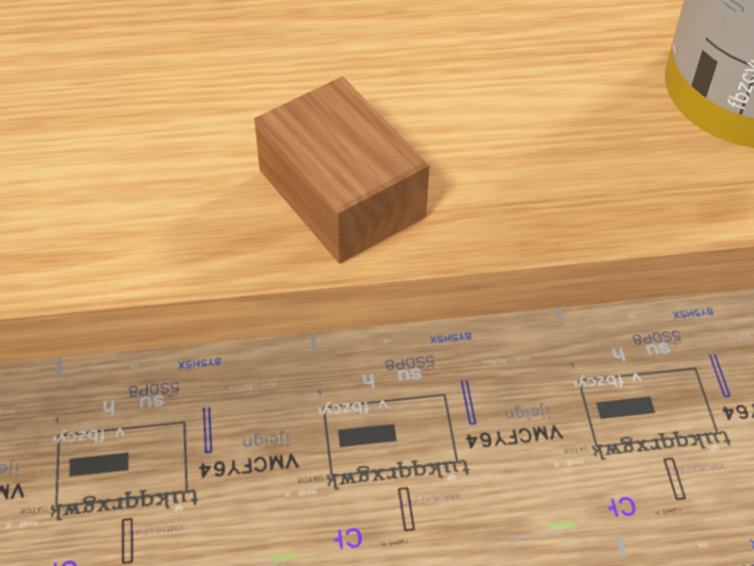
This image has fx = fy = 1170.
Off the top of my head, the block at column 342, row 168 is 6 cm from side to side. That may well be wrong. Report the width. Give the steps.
Depth ≈ 40.9 cm
Endpoints: (288, 102), (398, 231)
Apparent span = √((398 - 288)² + (231 - 102)²) = 170 px
True span = depth · apparent span / focal length = 40.9 · 170 / 1170 = 5.9 cm
